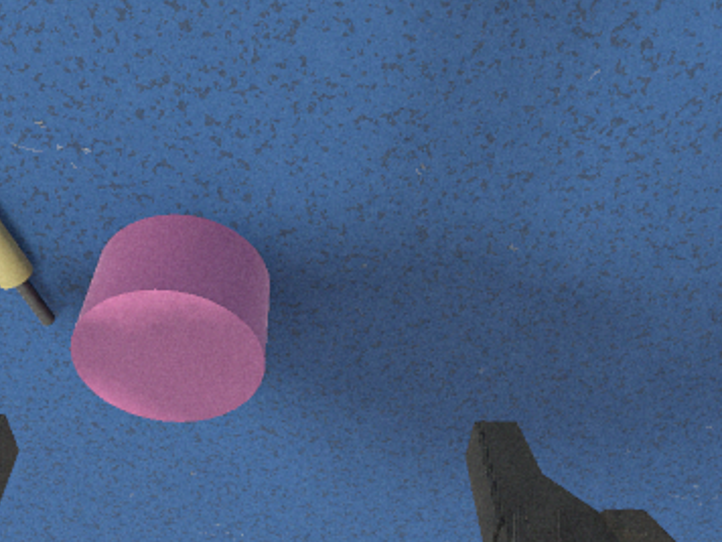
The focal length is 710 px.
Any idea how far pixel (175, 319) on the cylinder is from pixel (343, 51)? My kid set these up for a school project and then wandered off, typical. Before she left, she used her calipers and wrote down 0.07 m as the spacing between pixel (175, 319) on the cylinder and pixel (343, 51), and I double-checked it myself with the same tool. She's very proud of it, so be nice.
0.07 m
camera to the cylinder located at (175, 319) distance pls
about 0.16 m
